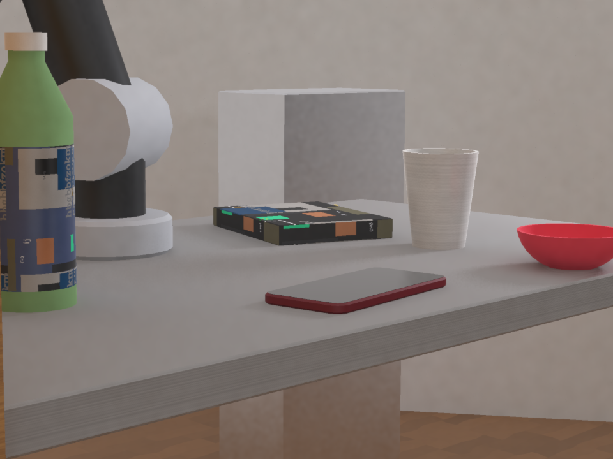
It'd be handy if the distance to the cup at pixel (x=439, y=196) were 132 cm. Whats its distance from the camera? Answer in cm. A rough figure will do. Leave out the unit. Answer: 123
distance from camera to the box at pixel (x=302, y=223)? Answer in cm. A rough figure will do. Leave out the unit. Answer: 127
